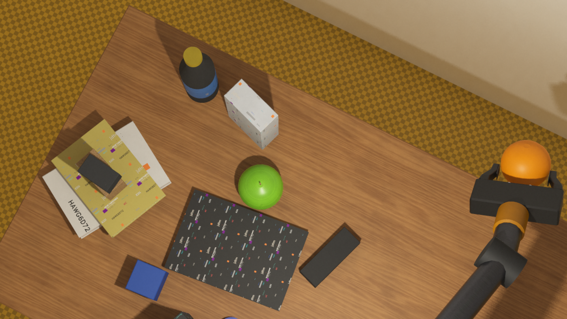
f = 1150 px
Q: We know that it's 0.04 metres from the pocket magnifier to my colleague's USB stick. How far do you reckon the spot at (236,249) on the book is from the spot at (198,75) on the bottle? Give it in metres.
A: 0.32
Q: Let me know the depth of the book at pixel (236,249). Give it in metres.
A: 2.02
